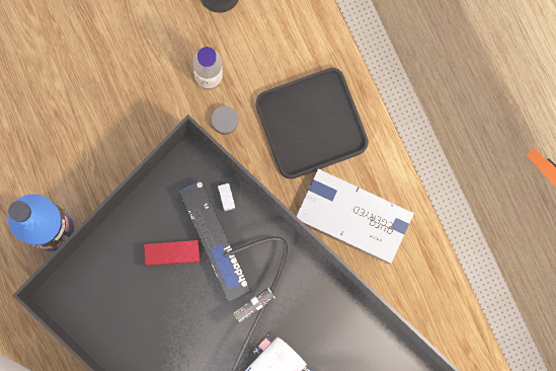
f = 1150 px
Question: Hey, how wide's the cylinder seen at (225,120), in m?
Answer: approximately 0.04 meters

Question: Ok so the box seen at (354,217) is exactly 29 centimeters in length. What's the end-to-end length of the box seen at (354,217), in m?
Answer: 0.29 meters

